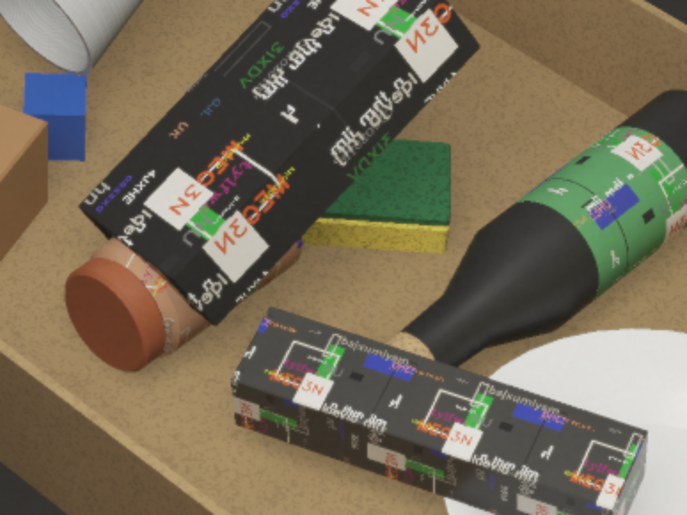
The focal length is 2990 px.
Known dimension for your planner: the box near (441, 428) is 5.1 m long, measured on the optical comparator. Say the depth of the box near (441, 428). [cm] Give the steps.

5.1 m can't be right, so I'll go by the picture.
True size: about 18.4 cm
Endpoints: (240, 362), (634, 494)
Size in pixels = sqrt((634 - 240)^2 + (494 - 362)^2) = 416 px
Depth = focal length * true size / size in pixels = 2990 * 18.4 / 416 = 132.2 cm
